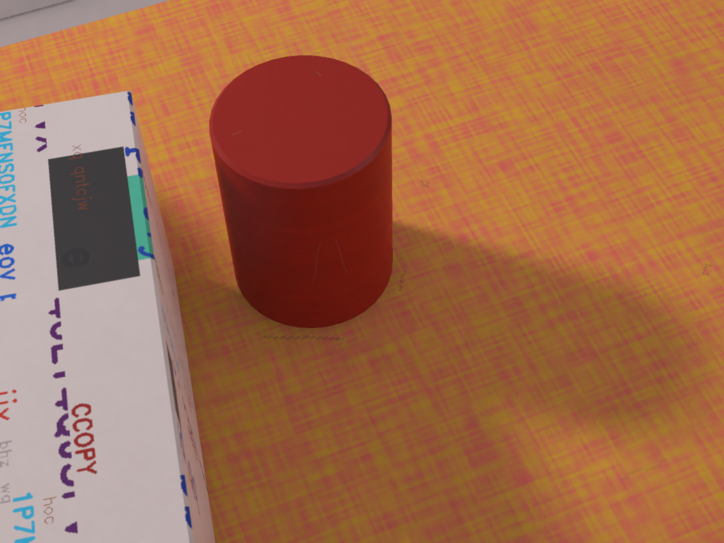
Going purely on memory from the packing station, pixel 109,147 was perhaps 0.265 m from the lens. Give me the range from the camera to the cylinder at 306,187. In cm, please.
Approximately 29.5 cm.
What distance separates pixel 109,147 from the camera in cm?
Roughly 28.8 cm.
